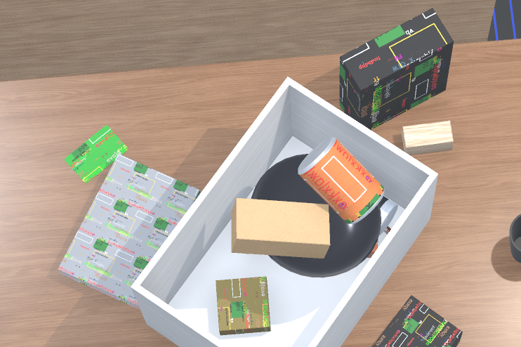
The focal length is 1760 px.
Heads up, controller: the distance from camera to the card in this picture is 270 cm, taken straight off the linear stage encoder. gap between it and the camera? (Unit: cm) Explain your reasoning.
Depth = 270.0 cm (from the question)
No estimate is needed, so the answer is 270.0 cm.
